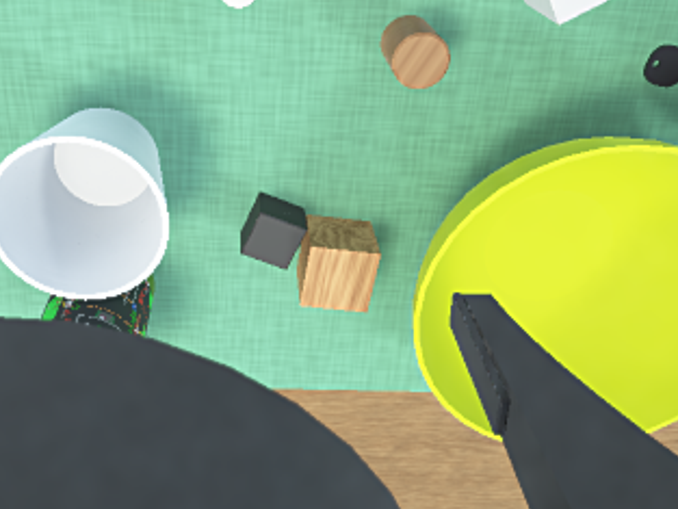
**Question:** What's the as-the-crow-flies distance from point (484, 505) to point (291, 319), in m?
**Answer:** 1.599

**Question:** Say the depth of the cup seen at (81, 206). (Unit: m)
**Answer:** 0.433

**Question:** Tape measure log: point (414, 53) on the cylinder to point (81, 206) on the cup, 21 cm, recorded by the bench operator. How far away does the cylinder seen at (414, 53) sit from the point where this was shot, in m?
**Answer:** 0.374

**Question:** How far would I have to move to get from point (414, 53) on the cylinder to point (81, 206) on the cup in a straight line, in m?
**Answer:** 0.21

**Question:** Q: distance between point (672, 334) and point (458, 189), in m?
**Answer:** 0.158

